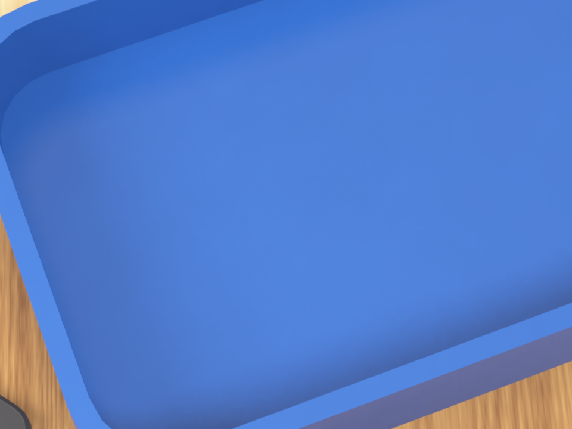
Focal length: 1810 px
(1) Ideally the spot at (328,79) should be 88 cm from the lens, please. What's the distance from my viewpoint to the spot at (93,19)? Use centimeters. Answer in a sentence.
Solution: The spot at (93,19) sits 65 cm from the camera.
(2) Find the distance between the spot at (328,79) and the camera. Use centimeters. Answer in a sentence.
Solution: The spot at (328,79) has a depth from the camera of 66.9 cm.
